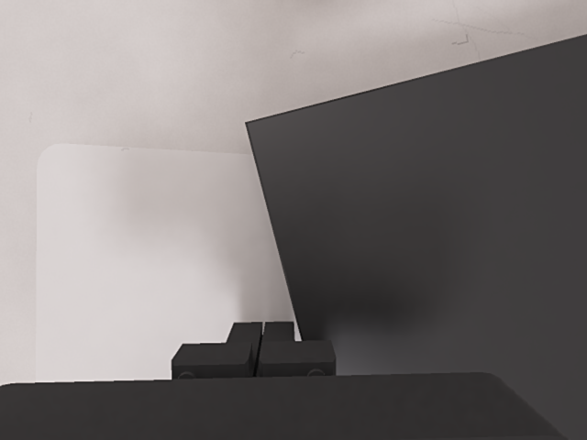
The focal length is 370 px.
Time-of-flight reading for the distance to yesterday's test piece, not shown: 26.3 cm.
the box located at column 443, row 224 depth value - 12.6 cm
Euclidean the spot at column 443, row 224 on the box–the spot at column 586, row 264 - 5.2 cm
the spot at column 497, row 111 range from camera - 12.3 cm
